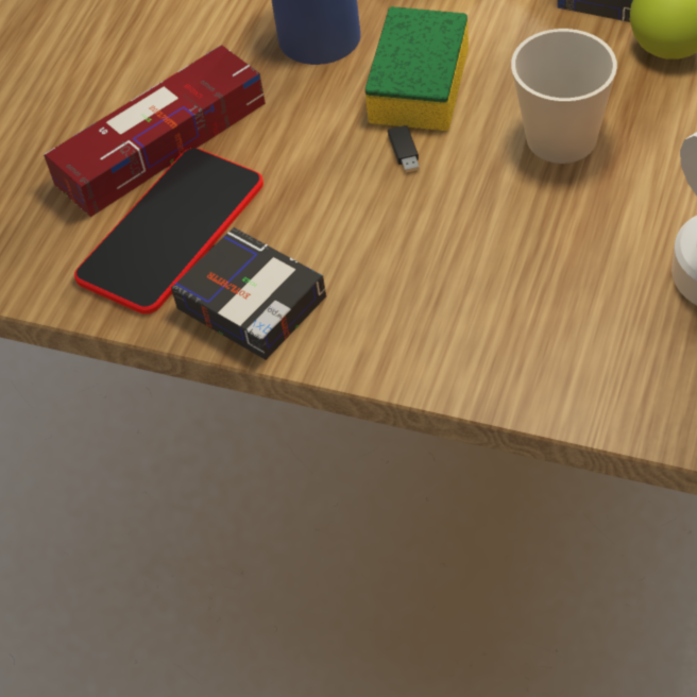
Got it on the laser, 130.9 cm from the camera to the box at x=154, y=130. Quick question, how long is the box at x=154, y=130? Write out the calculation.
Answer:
Depth: about 130.9 cm (given)
Opposite edges: (60, 190), (251, 67)
Apparent size = sqrt((251 - 60)^2 + (190 - 67)^2) = 227 px
Focal length: about 1460 px
True size = depth * apparent size / focal length = 130.9 * 227 / 1460 = 20.4 cm
